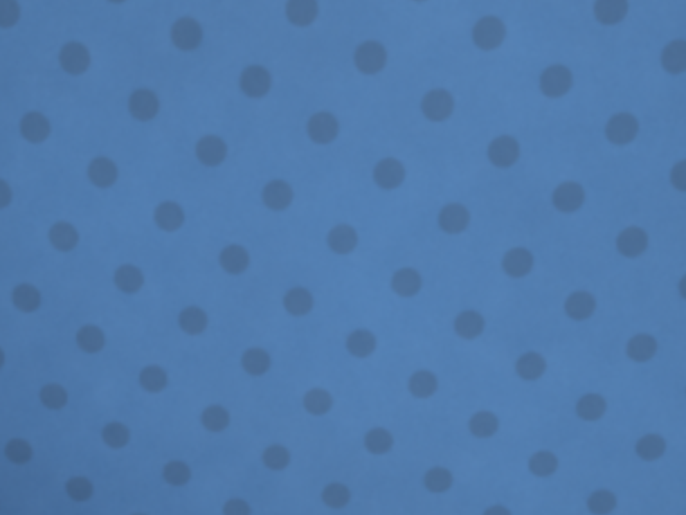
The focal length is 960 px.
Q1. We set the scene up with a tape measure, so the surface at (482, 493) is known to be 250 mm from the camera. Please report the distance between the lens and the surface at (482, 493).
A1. 250 mm.

